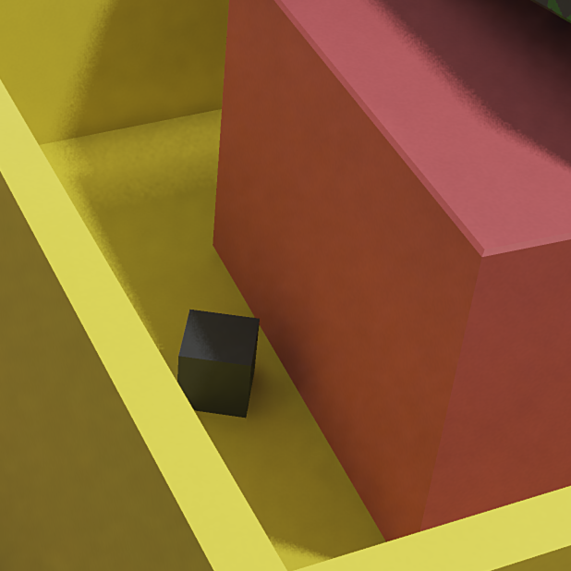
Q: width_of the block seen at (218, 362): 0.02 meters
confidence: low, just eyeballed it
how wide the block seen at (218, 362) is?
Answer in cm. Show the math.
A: Depth: about 31.3 cm
Opposite edges: (178, 358), (254, 368)
Span in pixels = sqrt((254 - 178)^2 + (368 - 358)^2) = 77 px
Focal length: about 1400 px
True span = depth * span in pixels / focal length = 31.3 * 77 / 1400 = 1.7 cm
